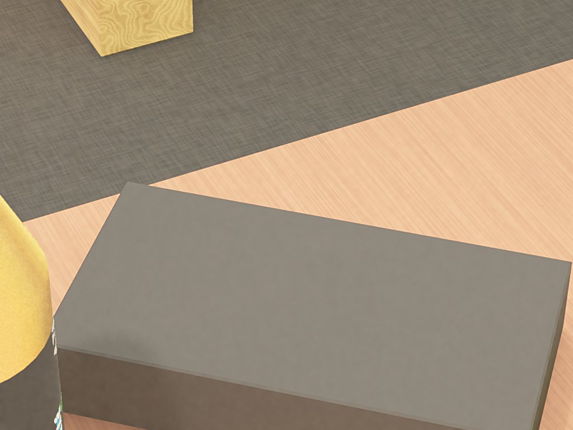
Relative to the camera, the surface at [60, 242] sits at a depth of 69.1 cm.
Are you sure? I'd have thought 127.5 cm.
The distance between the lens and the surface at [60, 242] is 69.1 cm.
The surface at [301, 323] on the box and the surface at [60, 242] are 12.1 cm apart.
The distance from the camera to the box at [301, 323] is 61.2 cm.
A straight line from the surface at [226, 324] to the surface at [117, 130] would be 136.1 cm long.
